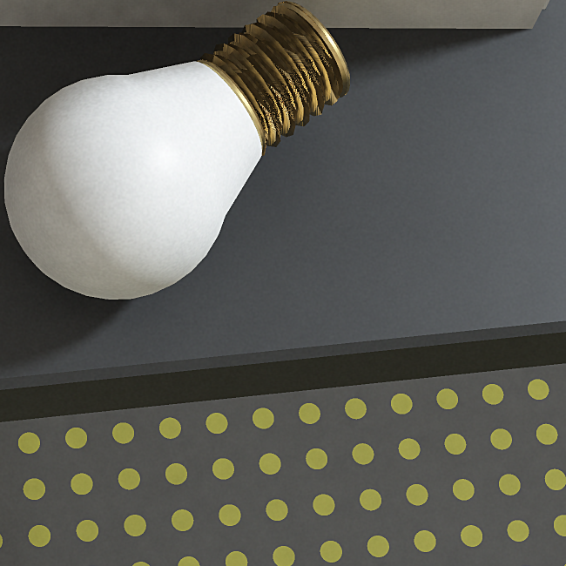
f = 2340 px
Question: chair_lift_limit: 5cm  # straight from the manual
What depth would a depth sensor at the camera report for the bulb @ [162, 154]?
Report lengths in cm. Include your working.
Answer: Physical size ~ 3.8 cm
Endpoints: (101, 76), (237, 194)
Apparent size = sqrt((237 - 101)**2 + (194 - 76)**2) = 180 px
Depth = focal length * physical size / apparent size = 2340 * 3.8 / 180 = 49.4 cm
